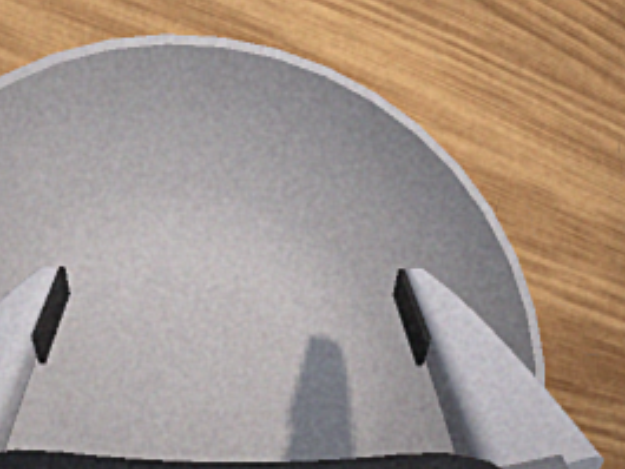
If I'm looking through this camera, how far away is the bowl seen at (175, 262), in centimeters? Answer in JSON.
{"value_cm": 15}
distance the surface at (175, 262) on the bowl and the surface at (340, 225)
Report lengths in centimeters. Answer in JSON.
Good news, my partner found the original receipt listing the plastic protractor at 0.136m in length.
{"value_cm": 4.6}
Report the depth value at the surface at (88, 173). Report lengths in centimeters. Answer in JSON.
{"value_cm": 13.9}
